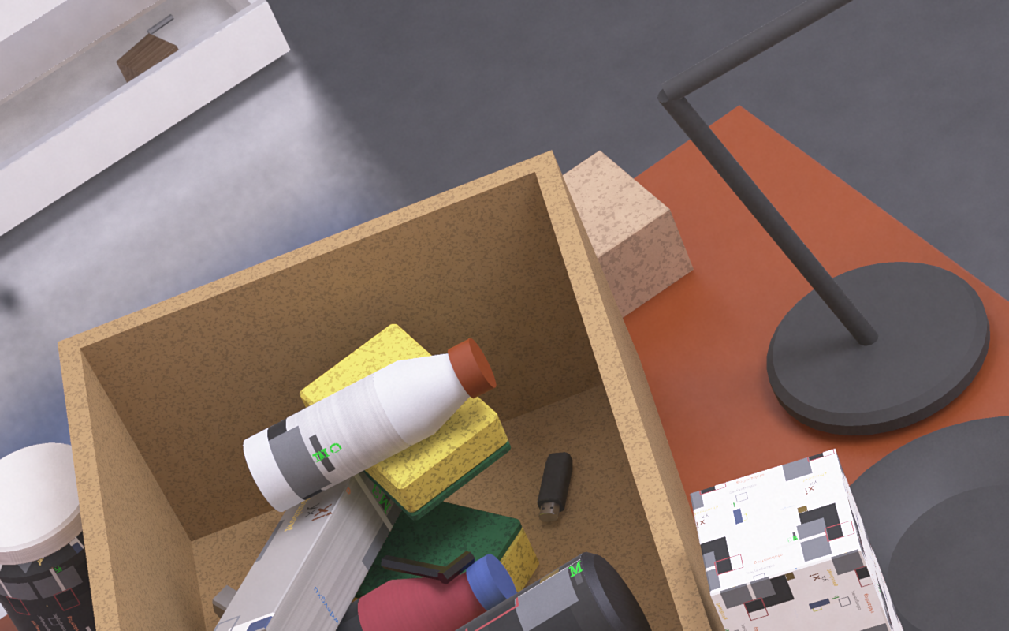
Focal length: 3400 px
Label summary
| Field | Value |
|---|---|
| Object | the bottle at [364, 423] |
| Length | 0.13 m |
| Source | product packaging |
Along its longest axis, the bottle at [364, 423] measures 0.13 m.
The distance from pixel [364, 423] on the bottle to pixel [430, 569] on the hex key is 0.08 m.
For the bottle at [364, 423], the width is 0.04 m.
